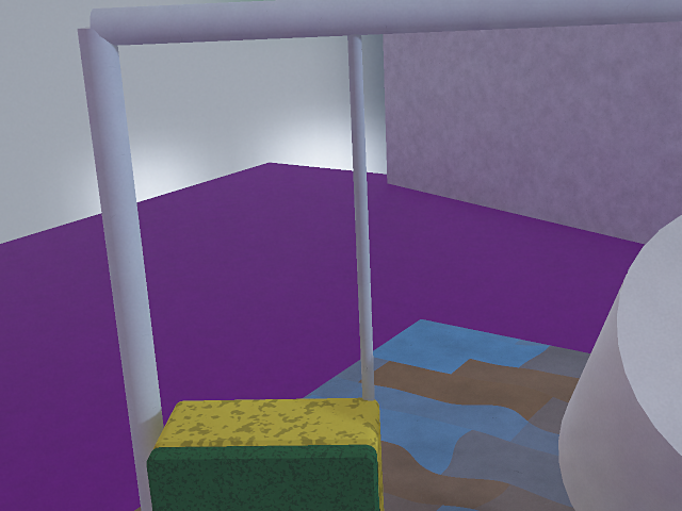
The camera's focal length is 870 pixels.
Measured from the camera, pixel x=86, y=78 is 237mm away.
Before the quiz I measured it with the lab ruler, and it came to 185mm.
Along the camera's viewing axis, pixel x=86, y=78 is 185mm out.
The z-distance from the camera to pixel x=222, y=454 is 187mm.
